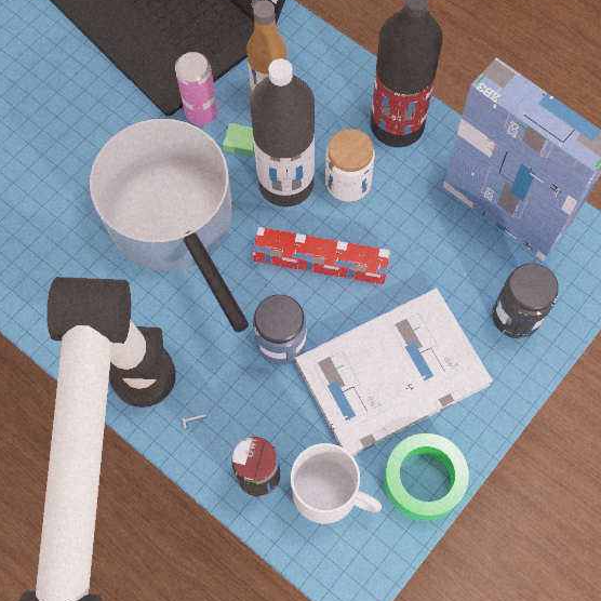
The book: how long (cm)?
24 centimeters.
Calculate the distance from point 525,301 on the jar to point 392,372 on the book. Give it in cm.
22 centimeters.
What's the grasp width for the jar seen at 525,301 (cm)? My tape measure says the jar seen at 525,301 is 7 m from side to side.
It looks closer to 7 centimeters, so I'd double-check that 7 m.
